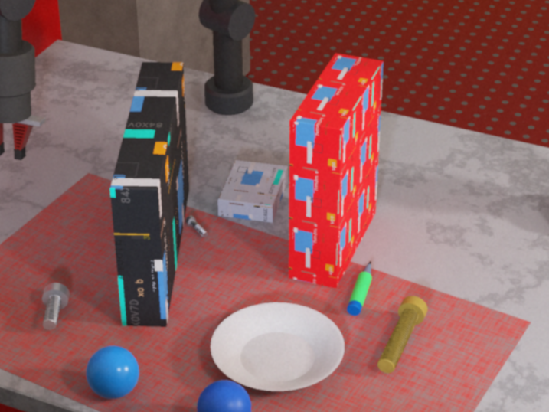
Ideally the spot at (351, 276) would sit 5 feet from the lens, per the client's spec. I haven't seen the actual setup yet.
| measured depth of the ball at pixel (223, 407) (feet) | 4.4 |
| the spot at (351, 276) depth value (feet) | 5.2 |
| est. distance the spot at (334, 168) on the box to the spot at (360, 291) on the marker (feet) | 0.5 |
